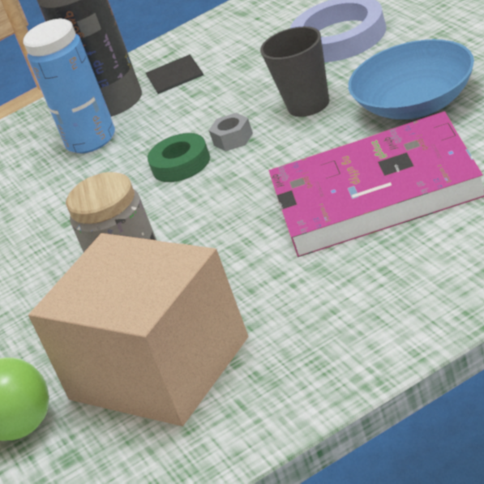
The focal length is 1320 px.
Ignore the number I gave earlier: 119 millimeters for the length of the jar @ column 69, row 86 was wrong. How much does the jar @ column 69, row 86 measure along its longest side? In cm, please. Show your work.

Distance ≈ 146.8 cm
Endpoints: (43, 22), (94, 150)
Size in pixels = √((94 - 43)² + (150 - 22)²) = 138 px
Real size = distance × size in pixels / focal length = 146.8 × 138 / 1320 = 15.3 cm
